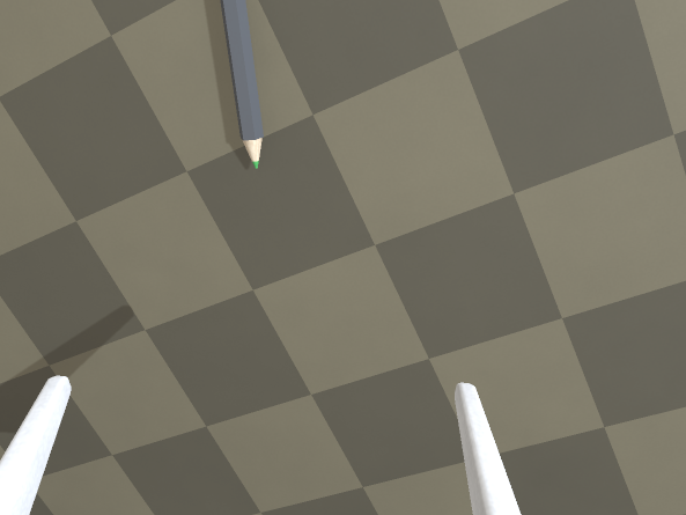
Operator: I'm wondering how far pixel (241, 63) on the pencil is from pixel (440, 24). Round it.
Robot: 6 cm.
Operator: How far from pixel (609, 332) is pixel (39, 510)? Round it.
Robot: 27 cm.
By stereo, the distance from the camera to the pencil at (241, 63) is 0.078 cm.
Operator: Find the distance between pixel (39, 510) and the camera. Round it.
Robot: 32 cm.
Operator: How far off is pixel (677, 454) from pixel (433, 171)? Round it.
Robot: 14 cm.
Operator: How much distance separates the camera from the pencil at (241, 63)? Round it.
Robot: About 21 cm, going by the photo. Is 0.078 cm a typo?
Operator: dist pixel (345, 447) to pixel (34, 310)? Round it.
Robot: 14 cm.
